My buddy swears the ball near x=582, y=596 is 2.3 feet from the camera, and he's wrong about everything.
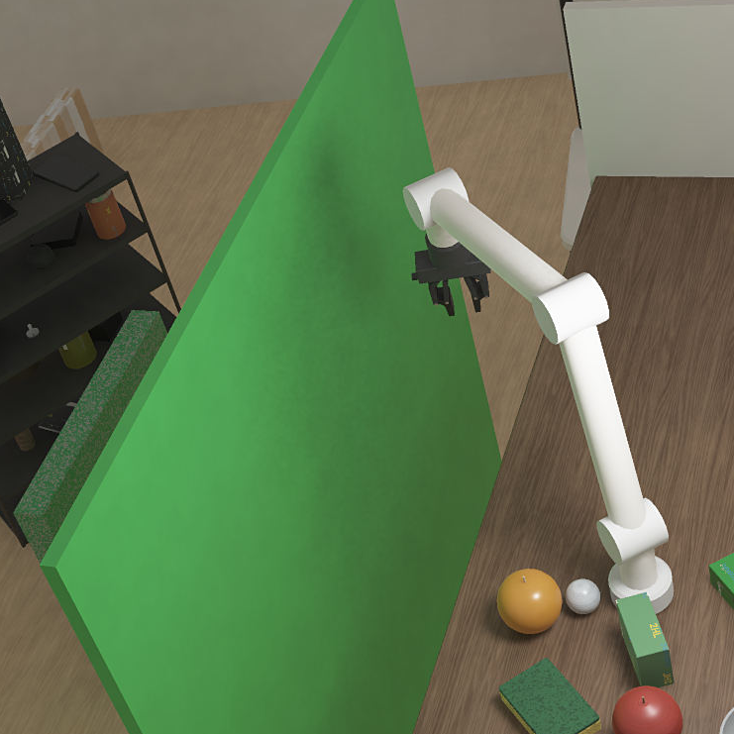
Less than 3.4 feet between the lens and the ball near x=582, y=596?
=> no
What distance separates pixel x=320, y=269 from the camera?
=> 7.7 feet
